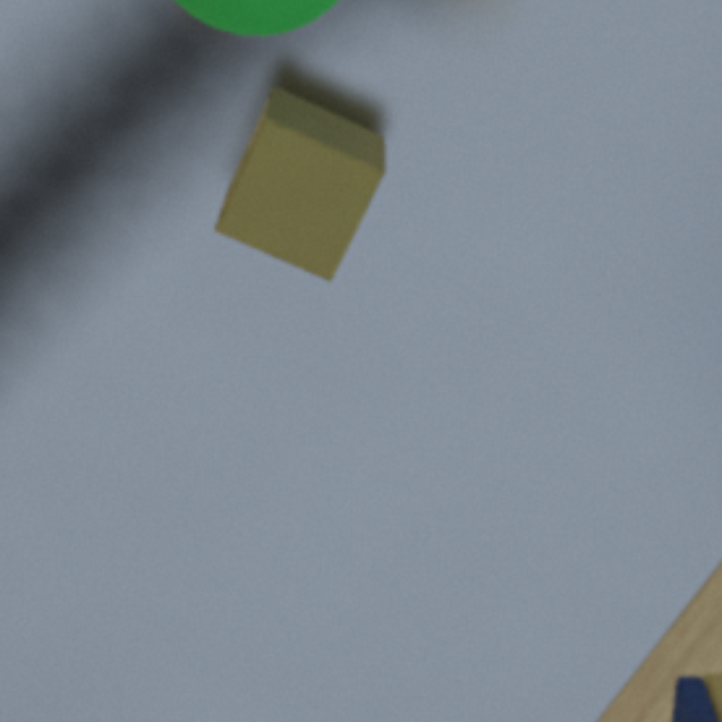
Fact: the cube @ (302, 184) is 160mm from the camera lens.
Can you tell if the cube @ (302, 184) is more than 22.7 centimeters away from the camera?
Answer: Nope.
